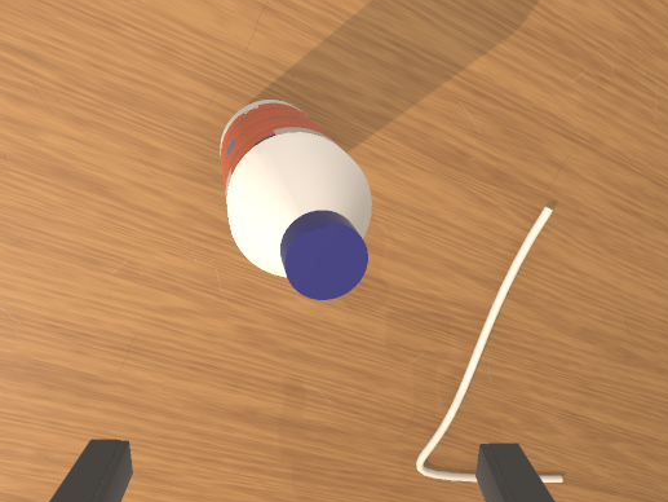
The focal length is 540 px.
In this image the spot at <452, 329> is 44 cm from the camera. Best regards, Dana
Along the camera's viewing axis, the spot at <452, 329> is 44 cm out.
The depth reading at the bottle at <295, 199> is 20.7 cm.
